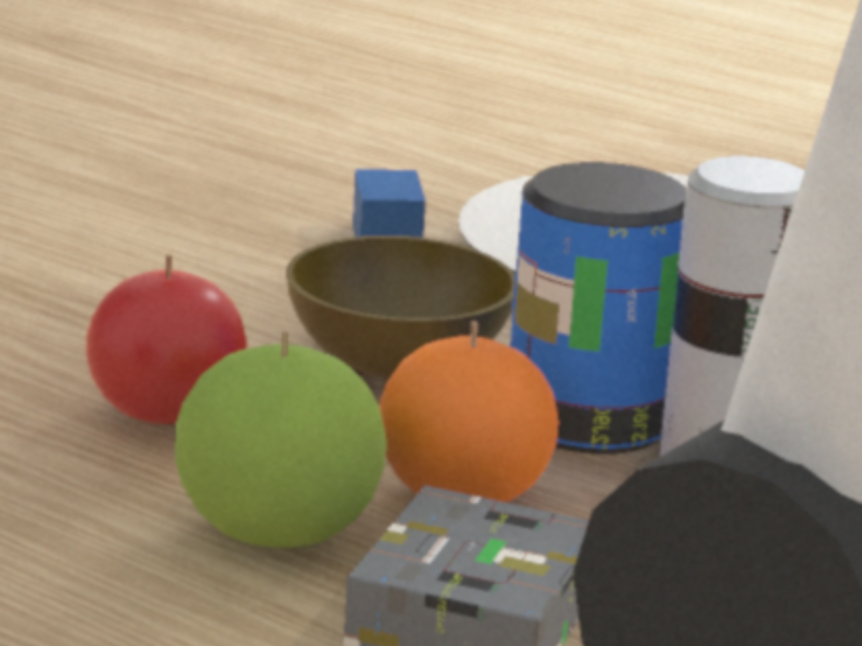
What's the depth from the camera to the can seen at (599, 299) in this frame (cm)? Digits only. 107
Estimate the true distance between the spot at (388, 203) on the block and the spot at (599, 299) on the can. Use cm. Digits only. 25
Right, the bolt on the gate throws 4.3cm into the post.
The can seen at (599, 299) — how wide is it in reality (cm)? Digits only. 7
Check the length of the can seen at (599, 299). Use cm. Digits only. 13
